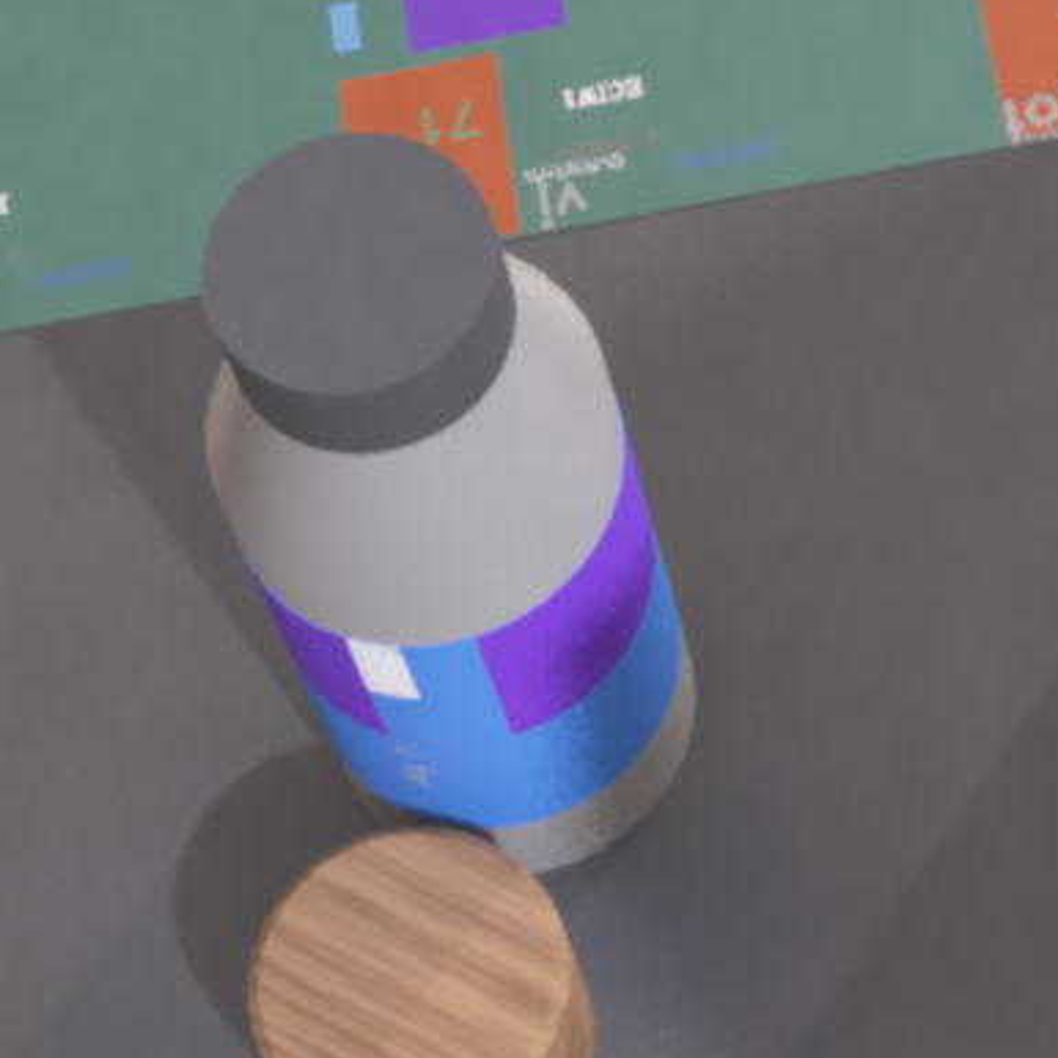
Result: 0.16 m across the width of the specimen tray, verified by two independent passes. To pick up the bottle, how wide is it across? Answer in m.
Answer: Probably around 0.042 m.
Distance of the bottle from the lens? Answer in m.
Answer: It's about 0.455 m away.
